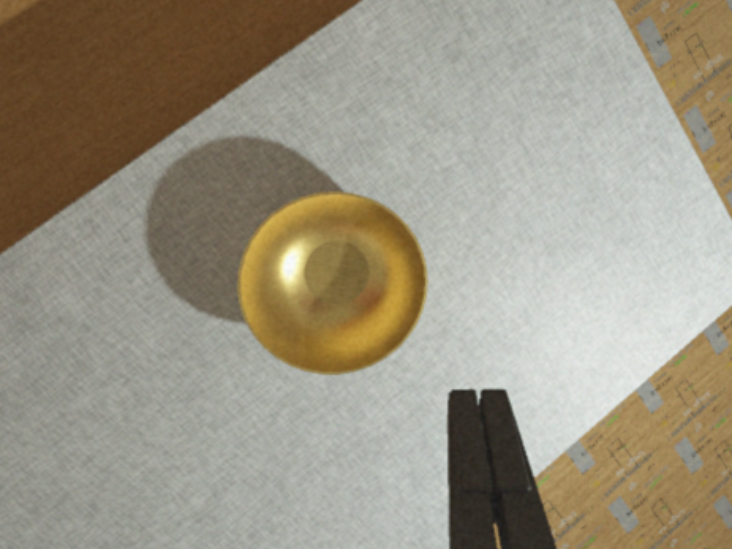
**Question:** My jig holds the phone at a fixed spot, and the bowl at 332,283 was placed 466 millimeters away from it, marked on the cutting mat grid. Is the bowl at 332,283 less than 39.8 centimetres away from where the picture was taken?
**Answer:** No.

